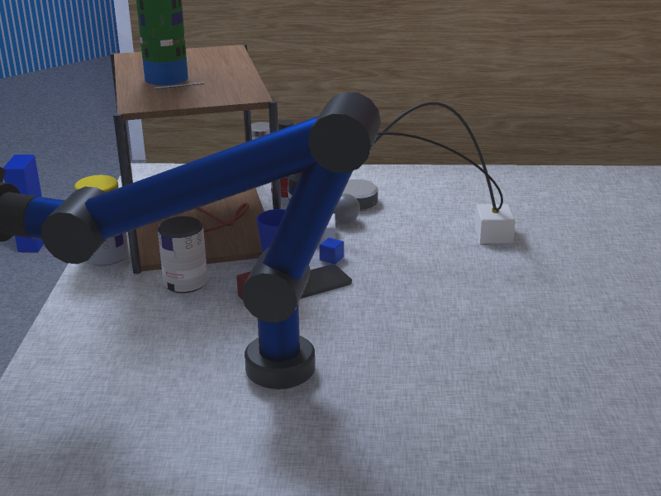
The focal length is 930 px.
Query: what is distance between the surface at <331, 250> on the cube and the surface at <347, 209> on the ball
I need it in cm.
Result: 14 centimeters
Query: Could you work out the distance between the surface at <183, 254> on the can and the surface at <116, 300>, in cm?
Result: 14 centimeters
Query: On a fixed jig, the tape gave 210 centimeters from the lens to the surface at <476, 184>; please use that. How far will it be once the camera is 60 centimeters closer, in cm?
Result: 150 centimeters
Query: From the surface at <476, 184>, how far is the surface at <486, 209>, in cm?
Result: 25 centimeters
